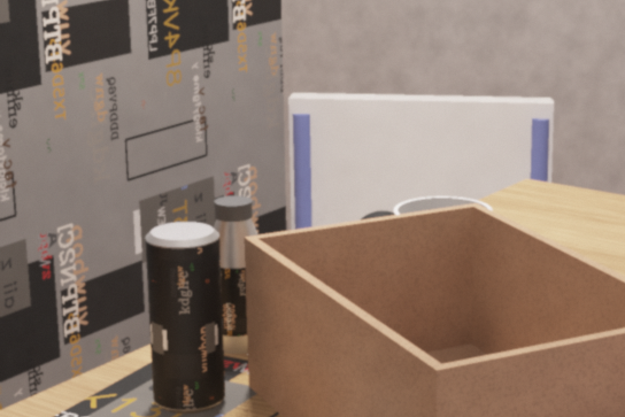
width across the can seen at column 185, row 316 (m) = 0.052
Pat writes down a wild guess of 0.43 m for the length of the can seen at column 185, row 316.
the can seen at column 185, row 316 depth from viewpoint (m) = 1.175
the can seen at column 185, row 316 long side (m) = 0.14
